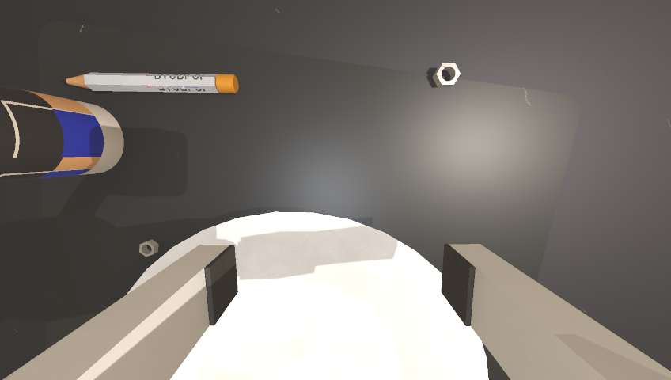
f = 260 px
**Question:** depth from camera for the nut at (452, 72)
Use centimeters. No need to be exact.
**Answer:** about 16 centimeters

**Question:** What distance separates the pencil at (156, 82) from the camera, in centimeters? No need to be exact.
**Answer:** about 16 centimeters

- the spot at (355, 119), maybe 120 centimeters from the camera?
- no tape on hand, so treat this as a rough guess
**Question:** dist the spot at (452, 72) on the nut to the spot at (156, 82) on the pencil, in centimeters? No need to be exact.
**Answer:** about 18 centimeters

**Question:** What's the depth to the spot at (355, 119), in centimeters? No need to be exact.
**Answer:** about 17 centimeters

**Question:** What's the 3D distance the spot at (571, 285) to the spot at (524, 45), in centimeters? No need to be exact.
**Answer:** about 17 centimeters

